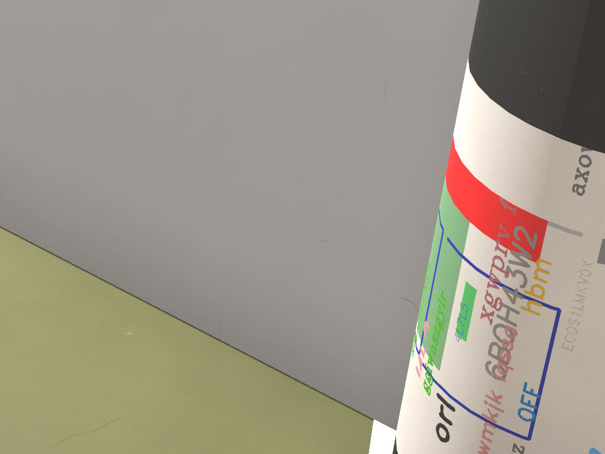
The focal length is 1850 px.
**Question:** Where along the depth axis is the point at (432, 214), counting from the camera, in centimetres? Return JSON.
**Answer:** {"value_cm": 56}

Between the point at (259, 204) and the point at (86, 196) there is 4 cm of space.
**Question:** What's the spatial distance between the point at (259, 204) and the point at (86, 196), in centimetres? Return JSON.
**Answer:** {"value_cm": 4}

